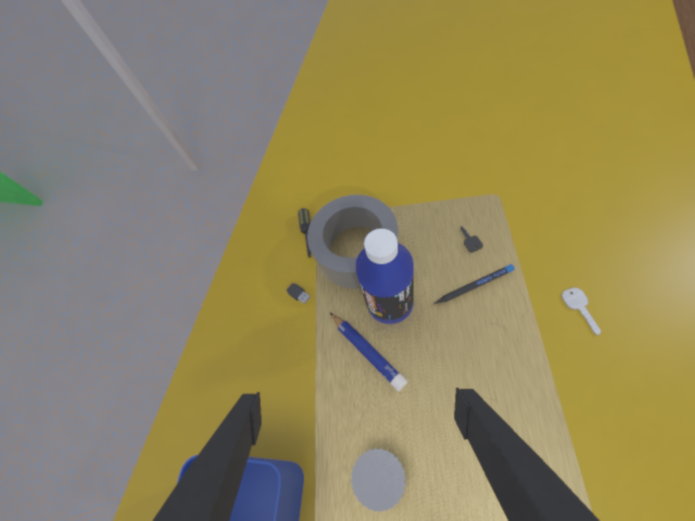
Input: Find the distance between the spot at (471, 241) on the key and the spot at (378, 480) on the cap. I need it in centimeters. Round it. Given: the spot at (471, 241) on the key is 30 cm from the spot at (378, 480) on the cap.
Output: 30 cm
